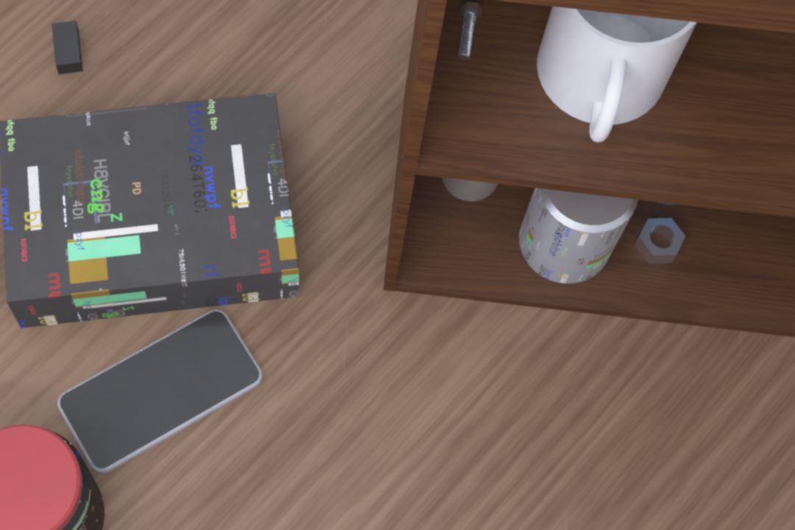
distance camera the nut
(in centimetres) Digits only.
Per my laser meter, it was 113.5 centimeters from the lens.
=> 113.5
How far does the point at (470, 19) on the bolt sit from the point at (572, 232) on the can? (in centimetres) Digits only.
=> 18.3
